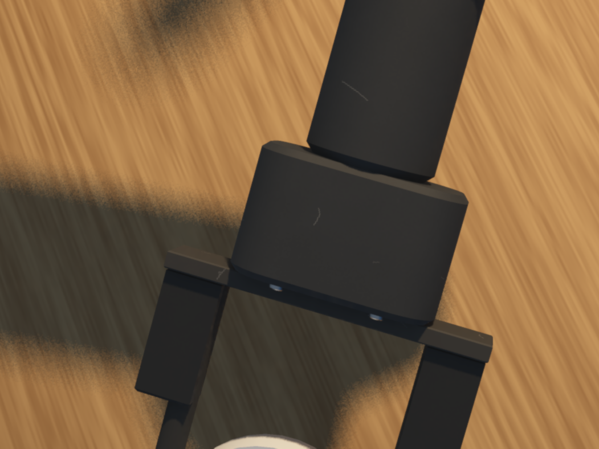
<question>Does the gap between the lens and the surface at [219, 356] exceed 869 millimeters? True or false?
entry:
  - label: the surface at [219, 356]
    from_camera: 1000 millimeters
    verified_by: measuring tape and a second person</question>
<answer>true</answer>
